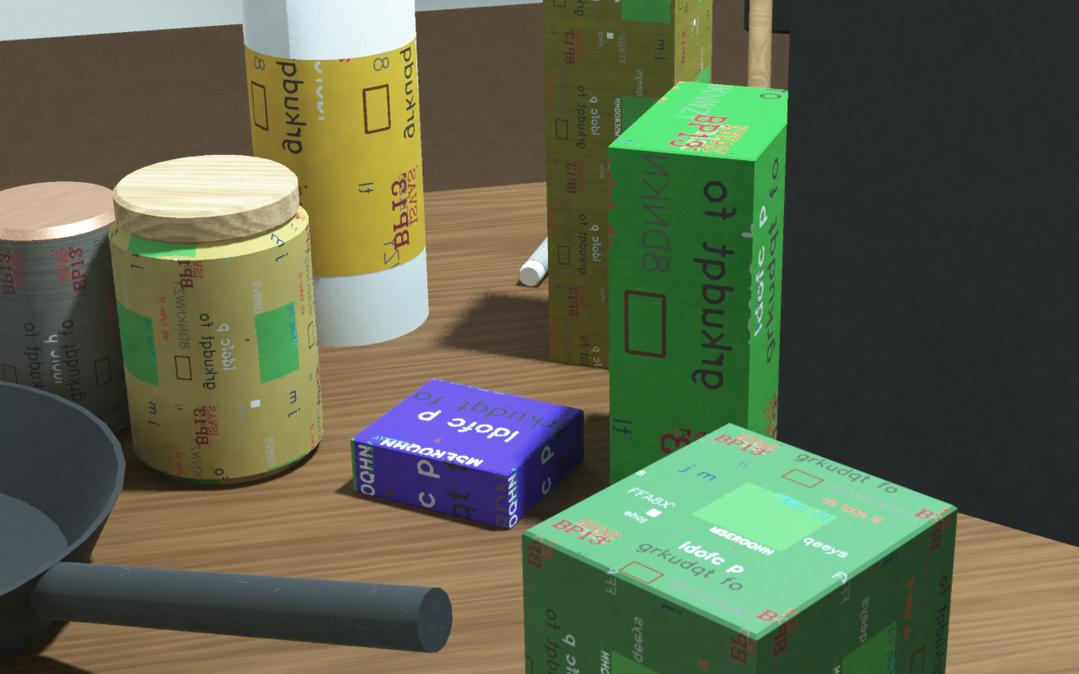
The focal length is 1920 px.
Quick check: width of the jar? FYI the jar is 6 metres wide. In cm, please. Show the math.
6 metres can't be right, so I'll go by the picture.
Depth ≈ 86.1 cm
Opposite edges: (120, 327), (314, 311)
Span in the image = √((314 − 120)² + (327 − 311)²) = 195 px
Real span = depth × span in the image / focal length = 86.1 × 195 / 1920 = 8.7 cm
